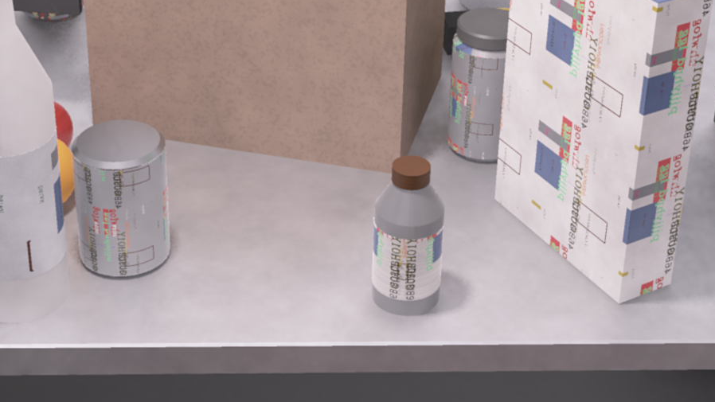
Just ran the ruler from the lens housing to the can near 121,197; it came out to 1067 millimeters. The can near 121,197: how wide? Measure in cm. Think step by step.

Depth = 106.7 cm (as stated)
Endpoints: (75, 201), (167, 196)
Span in pixels = √((167 − 75)² + (201 − 196)²) = 92 px
Focal length ≈ 1450 px
Real span = depth × span in pixels / focal length = 106.7 × 92 / 1450 = 6.8 cm
